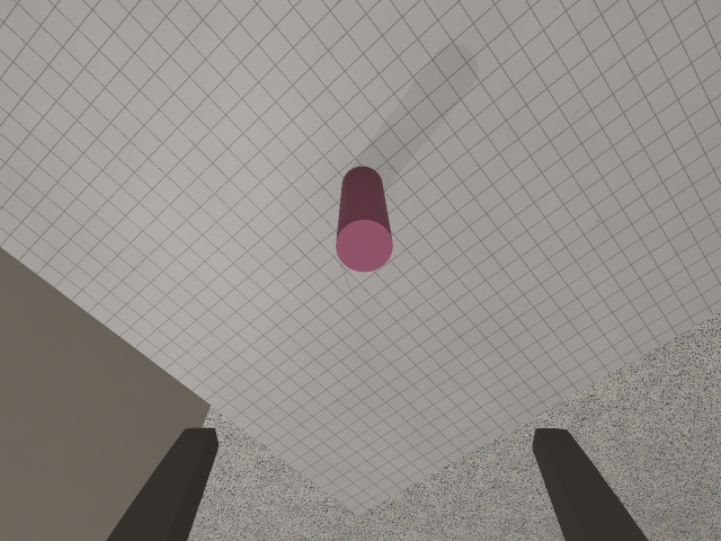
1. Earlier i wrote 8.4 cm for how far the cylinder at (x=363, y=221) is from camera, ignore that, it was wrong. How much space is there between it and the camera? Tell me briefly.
The scene depth at the cylinder at (x=363, y=221) is 16.6 cm.
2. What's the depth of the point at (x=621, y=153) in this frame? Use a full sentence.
Seen from the camera, the point at (x=621, y=153) lies at a depth of 23.1 cm.
